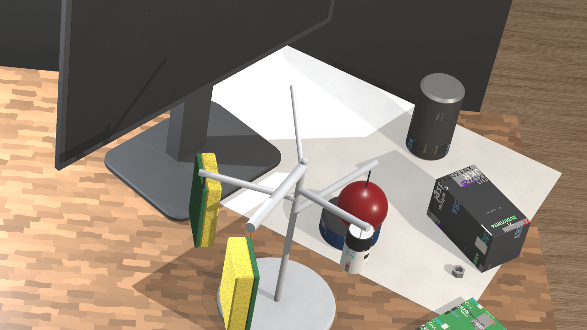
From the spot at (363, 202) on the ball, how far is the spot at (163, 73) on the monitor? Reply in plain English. 1 foot
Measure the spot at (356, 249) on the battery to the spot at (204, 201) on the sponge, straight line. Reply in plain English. About 0.7 feet, straight-line.
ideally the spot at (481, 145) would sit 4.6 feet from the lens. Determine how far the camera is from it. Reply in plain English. Roughly 7.6 feet from the viewpoint.
